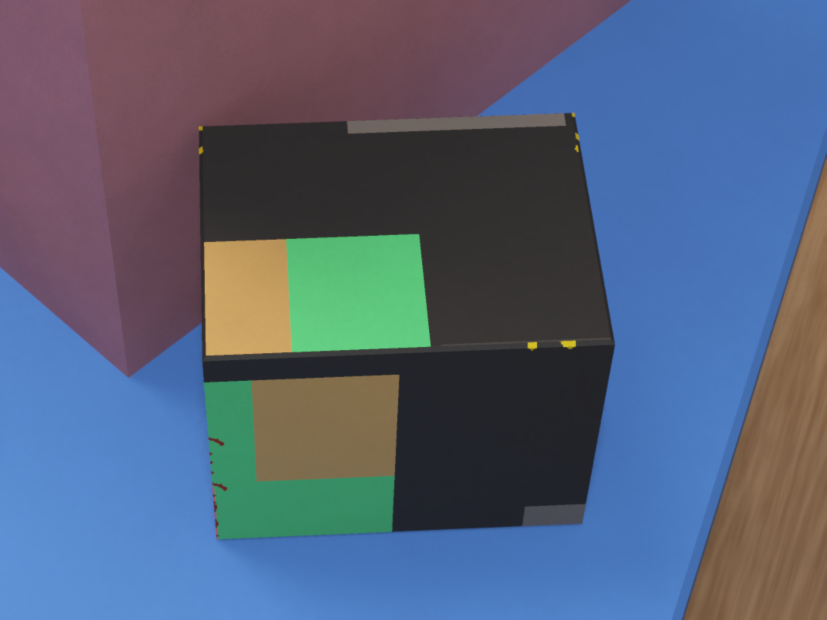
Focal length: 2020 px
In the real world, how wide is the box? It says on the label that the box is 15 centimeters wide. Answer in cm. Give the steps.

Real size = 15.0 cm (from the question)
No estimate is needed, so the answer is 15.0 cm.
